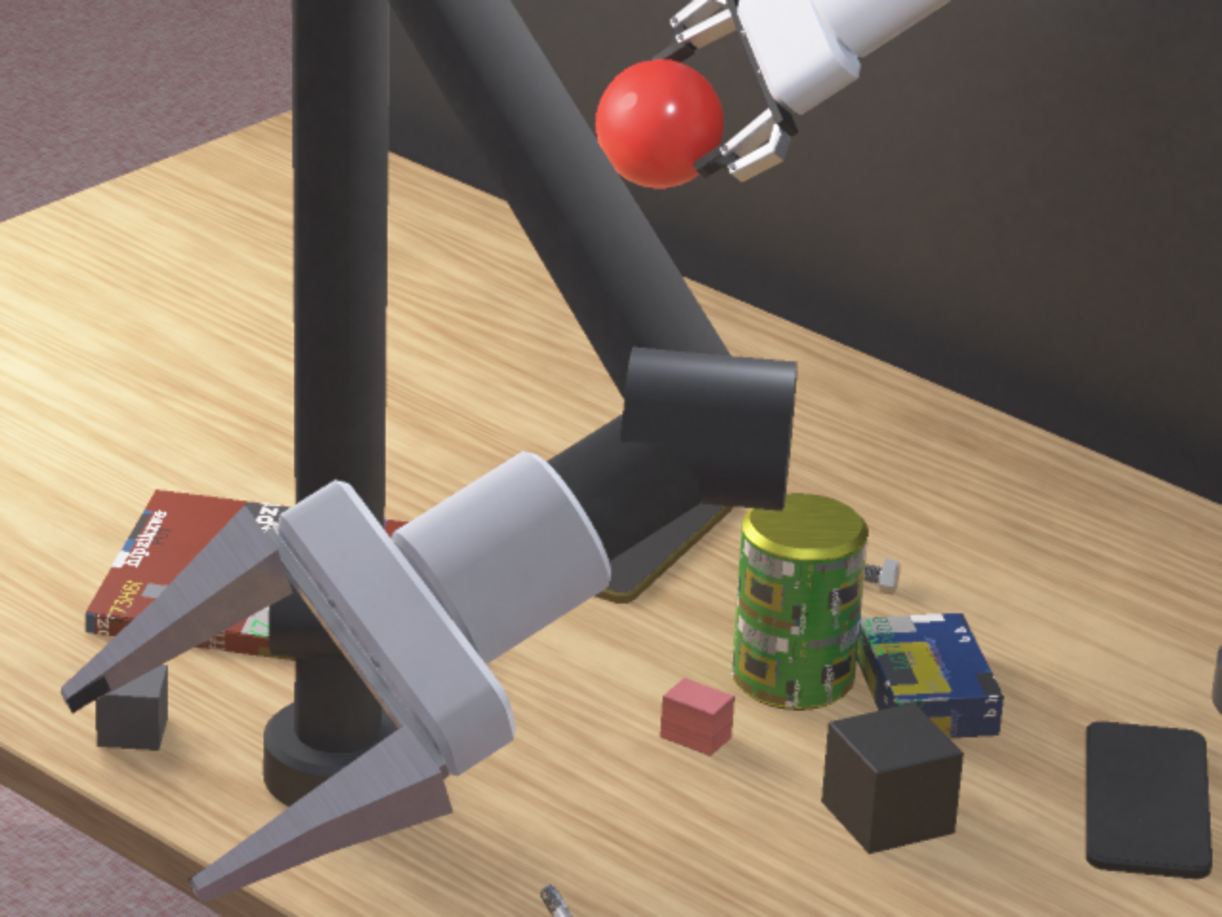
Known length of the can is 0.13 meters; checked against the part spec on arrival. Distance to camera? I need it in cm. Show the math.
Real size ≈ 13.0 cm, as given
Edges: (791, 710), (807, 494)
Size in the image = √((807 − 791)² + (710 − 494)²) = 217 px
Focal length ≈ 3870 px
Distance = focal length × real size ÷ size in the image = 3870 × 13.0 ÷ 217 = 231.8 cm
